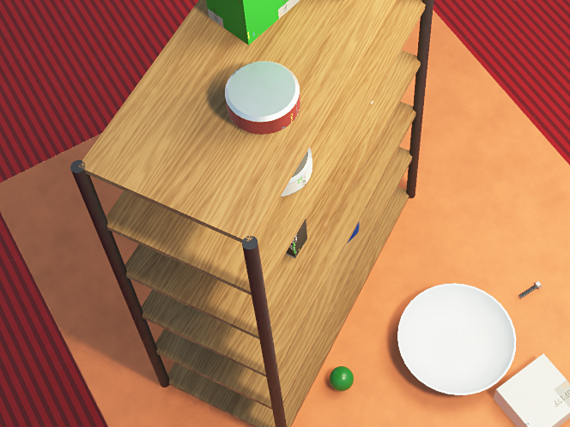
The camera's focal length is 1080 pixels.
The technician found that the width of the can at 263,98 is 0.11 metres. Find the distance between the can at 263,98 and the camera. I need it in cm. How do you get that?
True size ≈ 11.0 cm (given)
Edges: (225, 97), (300, 97)
Size in the image = 300 - 225 = 75 px
Distance from the camera = focal length · true size / size in the image = 1080 · 11.0 / 75 = 158.4 cm
